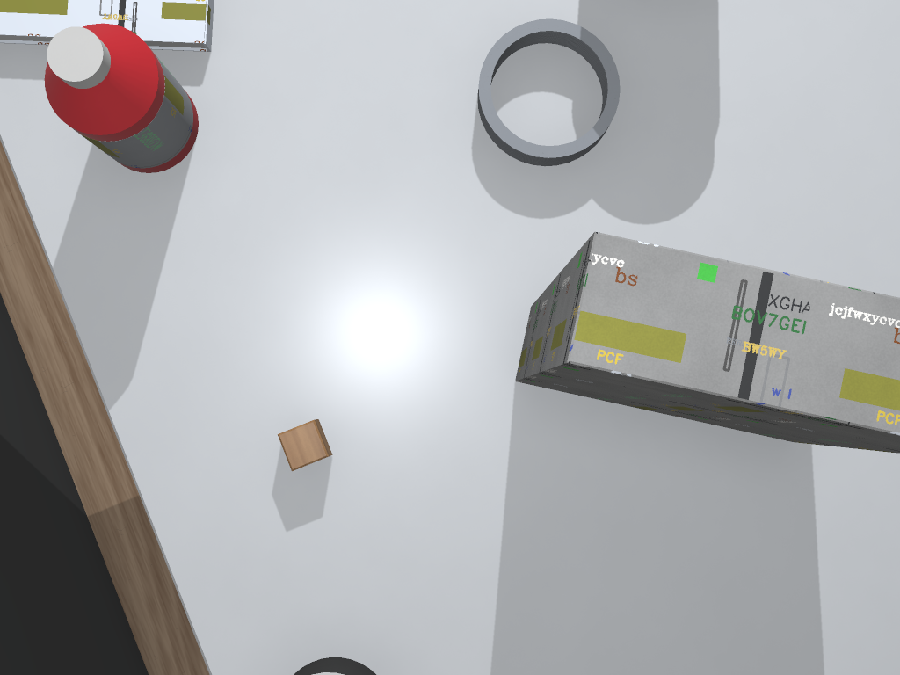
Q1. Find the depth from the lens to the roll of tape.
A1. Approx. 706 mm

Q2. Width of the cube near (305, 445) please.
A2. Approx. 27 mm

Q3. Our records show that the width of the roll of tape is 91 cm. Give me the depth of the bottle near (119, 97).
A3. Approx. 599 mm

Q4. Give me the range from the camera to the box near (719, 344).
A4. Approx. 400 mm

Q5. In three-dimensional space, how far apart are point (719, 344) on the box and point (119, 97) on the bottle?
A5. Approx. 374 mm

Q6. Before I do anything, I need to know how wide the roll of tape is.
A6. That 91 cm doesn't fit this picture. I'd estimate 91 mm.

